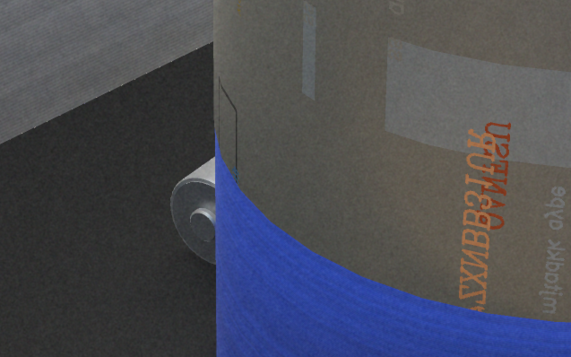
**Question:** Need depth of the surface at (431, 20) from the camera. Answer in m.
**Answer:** 0.257 m

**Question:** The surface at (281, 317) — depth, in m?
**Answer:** 0.295 m

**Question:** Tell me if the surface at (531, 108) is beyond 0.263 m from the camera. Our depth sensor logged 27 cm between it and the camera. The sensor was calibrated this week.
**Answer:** yes

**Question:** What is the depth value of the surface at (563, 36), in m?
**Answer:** 0.264 m

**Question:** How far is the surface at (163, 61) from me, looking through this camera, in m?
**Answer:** 0.416 m

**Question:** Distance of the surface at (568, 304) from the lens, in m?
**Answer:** 0.283 m

